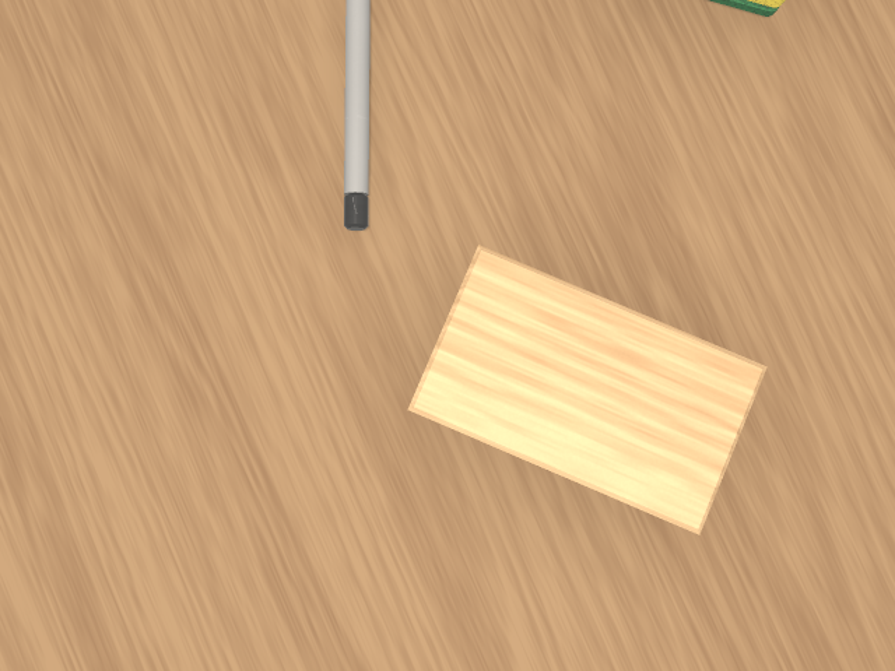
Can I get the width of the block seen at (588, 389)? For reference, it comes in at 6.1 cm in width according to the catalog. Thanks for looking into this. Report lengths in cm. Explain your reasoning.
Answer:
True size = 6.1 cm (as stated)
So the width is 6.1 cm.
